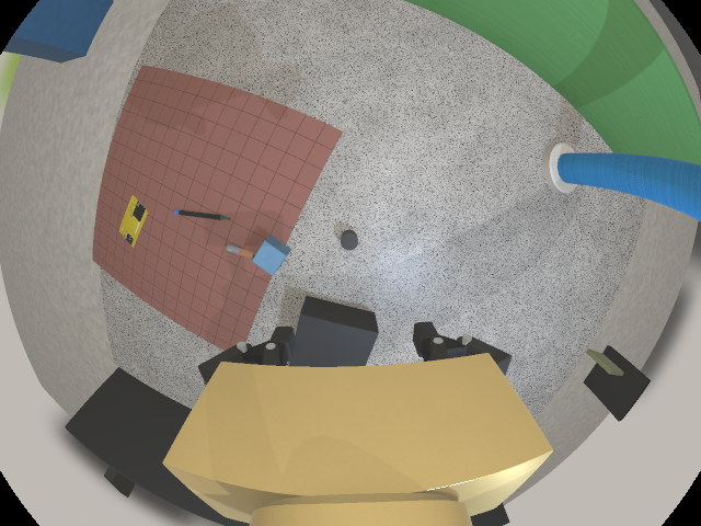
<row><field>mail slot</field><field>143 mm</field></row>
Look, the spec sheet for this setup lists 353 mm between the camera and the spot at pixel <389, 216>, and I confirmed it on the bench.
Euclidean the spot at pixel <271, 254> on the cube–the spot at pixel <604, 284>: 736 mm
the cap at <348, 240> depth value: 337 mm
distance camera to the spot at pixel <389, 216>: 353 mm
